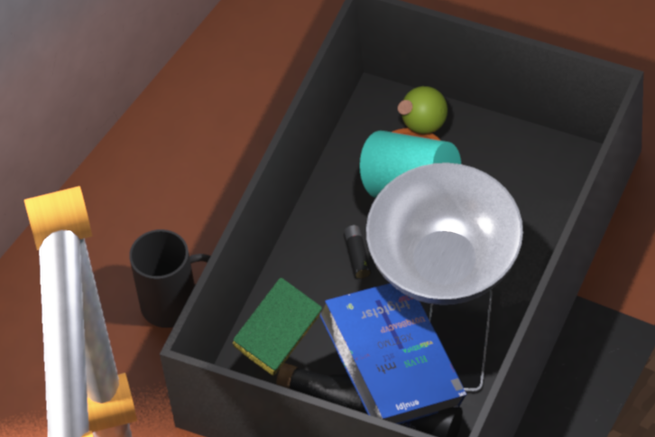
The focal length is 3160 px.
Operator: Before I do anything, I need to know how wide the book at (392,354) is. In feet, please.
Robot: 0.4
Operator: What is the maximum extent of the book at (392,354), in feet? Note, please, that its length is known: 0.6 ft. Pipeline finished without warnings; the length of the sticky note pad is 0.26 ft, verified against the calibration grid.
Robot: 0.6
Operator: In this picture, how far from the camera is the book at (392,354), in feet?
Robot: 13.1
